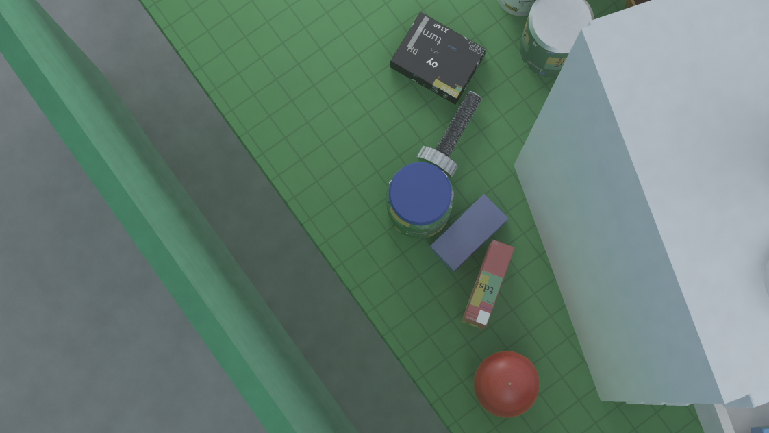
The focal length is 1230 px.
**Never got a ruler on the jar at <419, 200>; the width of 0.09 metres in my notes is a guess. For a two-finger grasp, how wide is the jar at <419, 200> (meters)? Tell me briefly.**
0.07 metres

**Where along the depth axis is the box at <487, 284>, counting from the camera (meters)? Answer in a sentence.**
That's 1.36 metres.

